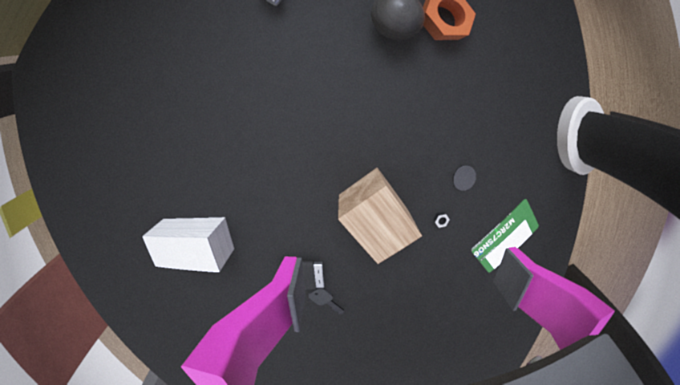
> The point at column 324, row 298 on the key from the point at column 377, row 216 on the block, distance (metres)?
The Euclidean distance from the point at column 324, row 298 on the key to the point at column 377, row 216 on the block measures 0.142 m.
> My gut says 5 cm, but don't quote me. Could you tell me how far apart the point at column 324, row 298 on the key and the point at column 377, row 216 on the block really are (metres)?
The distance from the point at column 324, row 298 on the key to the point at column 377, row 216 on the block is 0.142 m.
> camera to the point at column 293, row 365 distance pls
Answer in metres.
The scene depth at the point at column 293, row 365 is 0.329 m.
